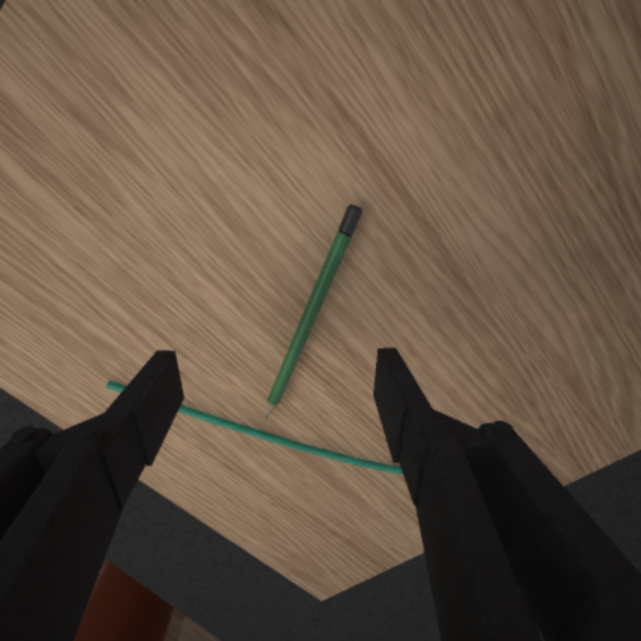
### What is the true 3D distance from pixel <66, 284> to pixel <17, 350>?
0.056 m

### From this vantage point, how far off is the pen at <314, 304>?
0.168 m

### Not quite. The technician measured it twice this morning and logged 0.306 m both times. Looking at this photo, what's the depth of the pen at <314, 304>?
0.306 m

